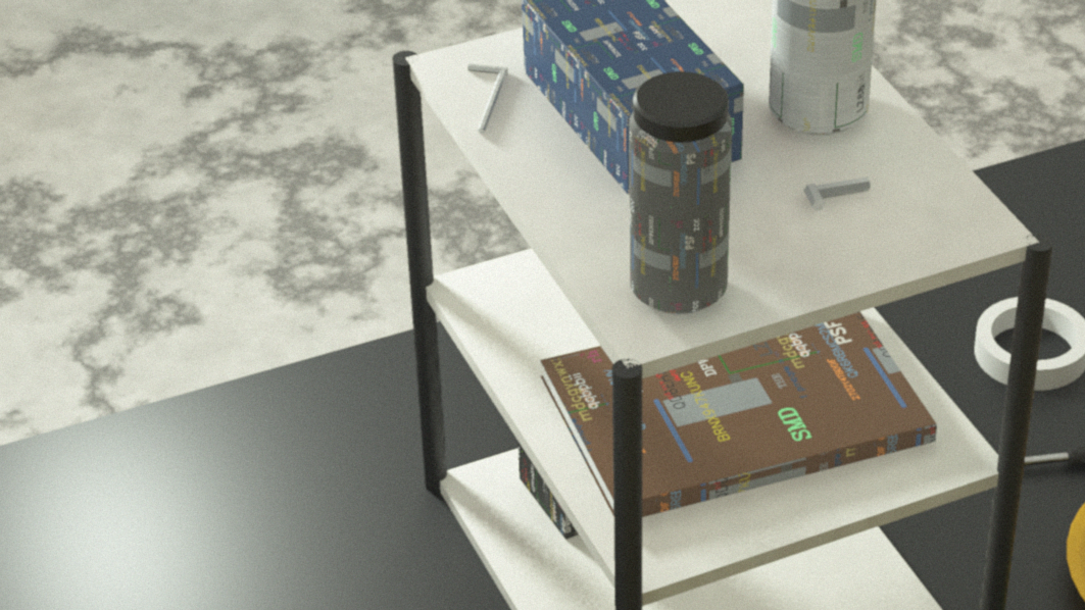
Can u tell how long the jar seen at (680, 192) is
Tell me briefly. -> About 0.5 ft.
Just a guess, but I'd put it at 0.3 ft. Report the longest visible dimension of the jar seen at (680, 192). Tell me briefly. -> I'd put the jar seen at (680, 192) at 0.5 ft.
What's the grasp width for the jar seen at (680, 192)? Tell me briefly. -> Around 0.2 ft, I'd say.
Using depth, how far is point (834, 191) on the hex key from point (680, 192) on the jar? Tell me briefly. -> I'd say 0.6 ft.
